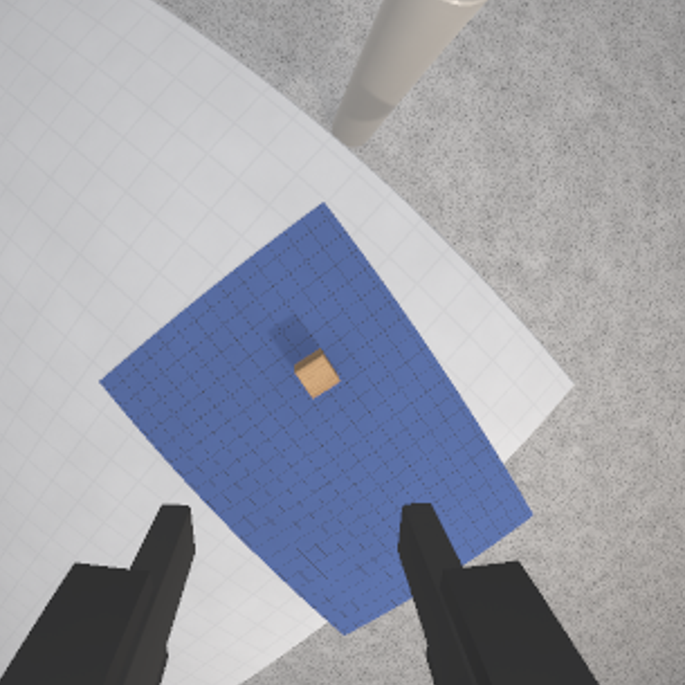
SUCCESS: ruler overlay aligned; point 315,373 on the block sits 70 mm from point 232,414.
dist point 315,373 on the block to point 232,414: 70 mm
